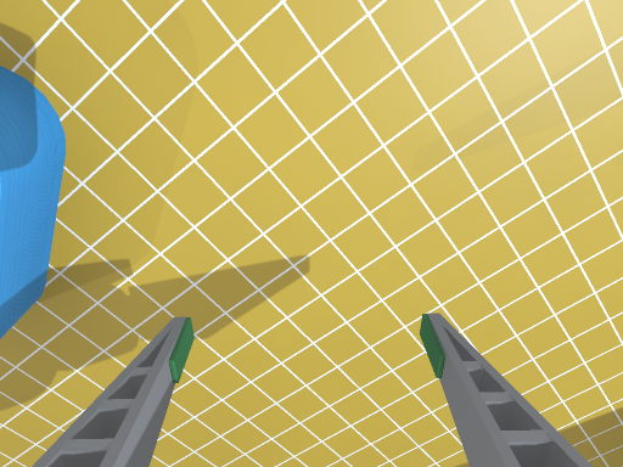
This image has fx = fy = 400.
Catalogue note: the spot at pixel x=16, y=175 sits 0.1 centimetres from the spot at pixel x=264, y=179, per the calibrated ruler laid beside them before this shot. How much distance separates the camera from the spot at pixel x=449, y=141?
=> roughly 16.1 centimetres
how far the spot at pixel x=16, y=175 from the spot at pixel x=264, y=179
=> It looks closer to 8.3 centimetres, so I'd double-check that 0.1 centimetres.
